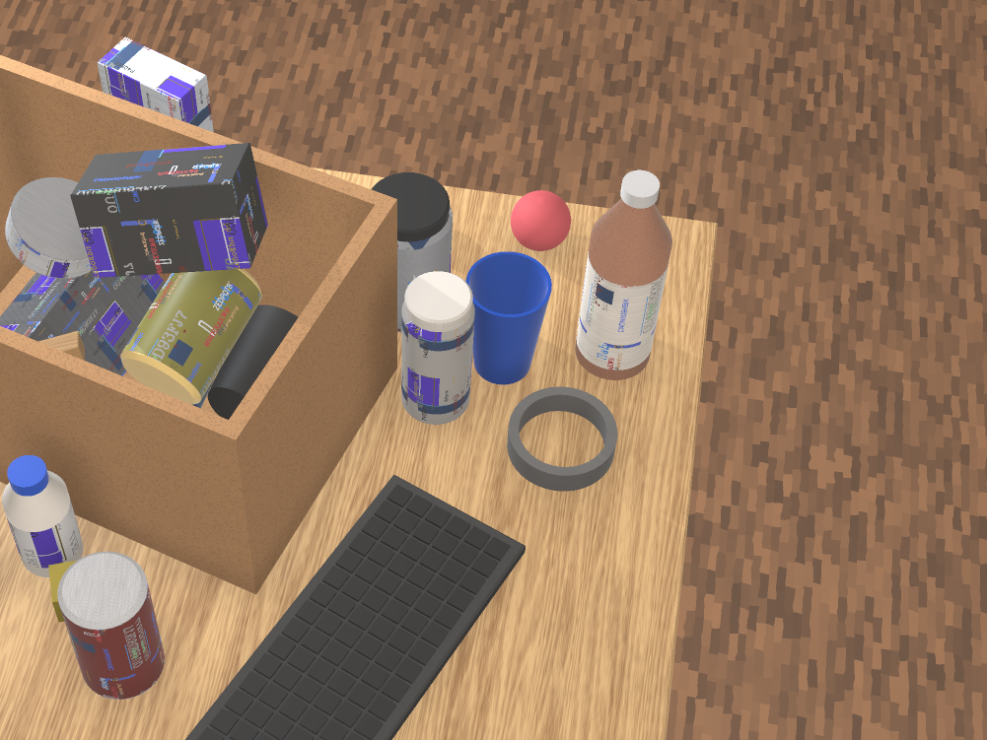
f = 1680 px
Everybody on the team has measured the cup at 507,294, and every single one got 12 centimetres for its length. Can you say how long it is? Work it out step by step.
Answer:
Physical span ~ 12.0 cm (as stated)
So the length is 12.0 cm.
